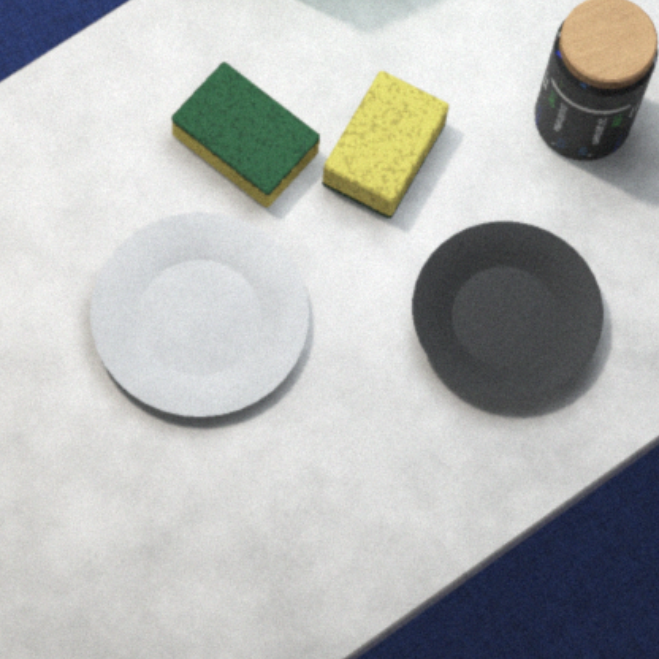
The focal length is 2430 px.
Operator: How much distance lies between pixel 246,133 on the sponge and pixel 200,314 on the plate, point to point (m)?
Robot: 0.16m
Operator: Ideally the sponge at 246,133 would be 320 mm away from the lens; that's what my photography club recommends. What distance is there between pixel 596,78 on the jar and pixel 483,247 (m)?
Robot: 0.18m
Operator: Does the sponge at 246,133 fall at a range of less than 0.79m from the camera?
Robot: no
